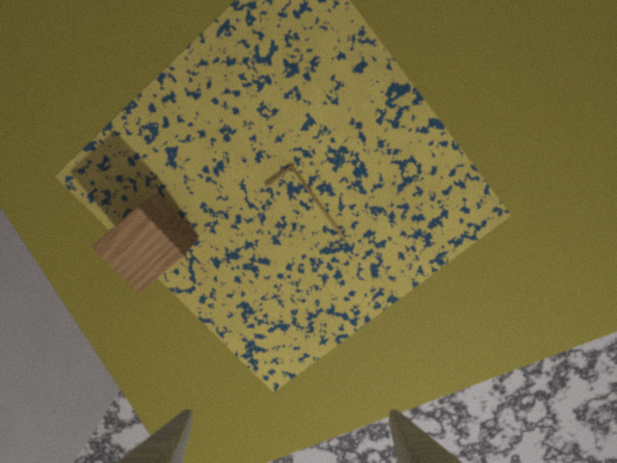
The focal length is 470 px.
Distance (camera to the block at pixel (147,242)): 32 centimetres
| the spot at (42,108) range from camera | 34 centimetres |
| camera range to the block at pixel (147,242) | 32 centimetres |
